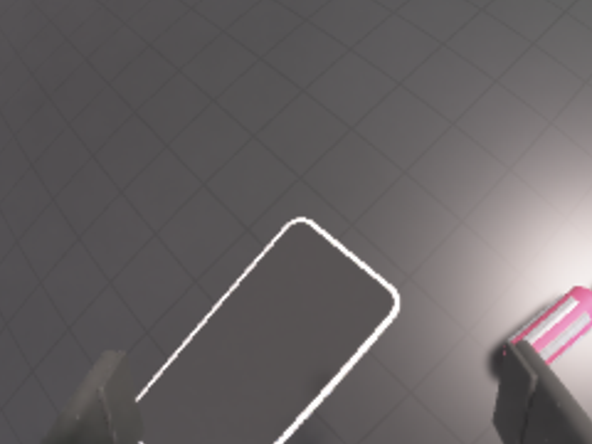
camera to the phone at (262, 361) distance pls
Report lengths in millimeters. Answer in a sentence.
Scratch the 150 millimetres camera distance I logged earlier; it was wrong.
Seen from the camera, the phone at (262, 361) lies at a depth of 220 millimetres.
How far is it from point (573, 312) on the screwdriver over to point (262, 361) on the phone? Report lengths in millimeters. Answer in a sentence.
Taking depth into account, point (573, 312) on the screwdriver and point (262, 361) on the phone are 140 millimetres apart.
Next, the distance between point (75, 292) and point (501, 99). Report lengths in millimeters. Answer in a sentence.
The vector from point (75, 292) to point (501, 99) has a length of 259 millimetres.
